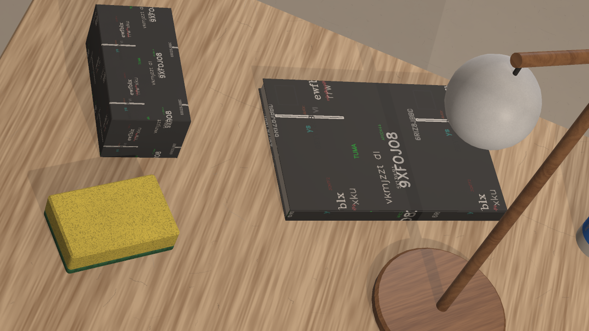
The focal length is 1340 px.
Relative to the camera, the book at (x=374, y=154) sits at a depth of 134.9 centimeters.
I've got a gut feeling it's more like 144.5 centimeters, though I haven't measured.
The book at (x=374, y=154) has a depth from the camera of 134.9 centimeters.
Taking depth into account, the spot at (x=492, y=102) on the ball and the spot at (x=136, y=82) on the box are 45.8 centimeters apart.
